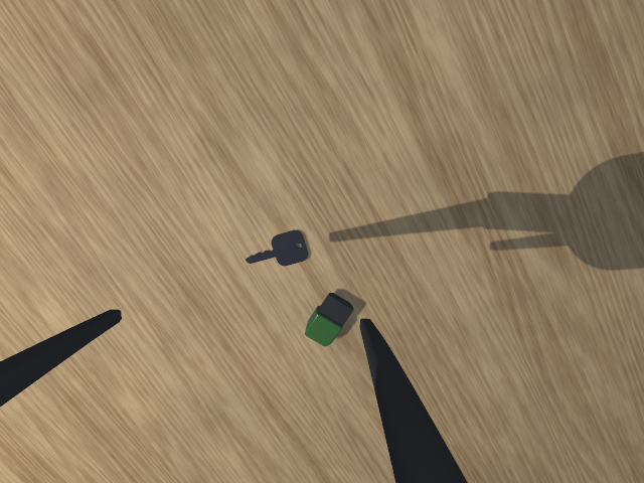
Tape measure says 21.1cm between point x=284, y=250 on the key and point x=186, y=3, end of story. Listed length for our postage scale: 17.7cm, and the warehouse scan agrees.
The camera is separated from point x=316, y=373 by 30.6cm.
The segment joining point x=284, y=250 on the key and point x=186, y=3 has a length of 21.1cm.
